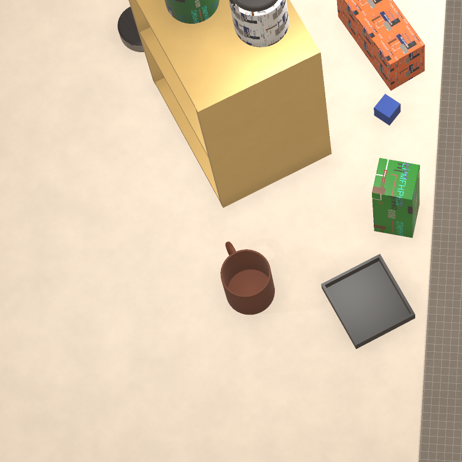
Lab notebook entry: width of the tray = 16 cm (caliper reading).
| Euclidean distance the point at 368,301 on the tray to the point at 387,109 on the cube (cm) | 47 |
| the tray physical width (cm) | 16 |
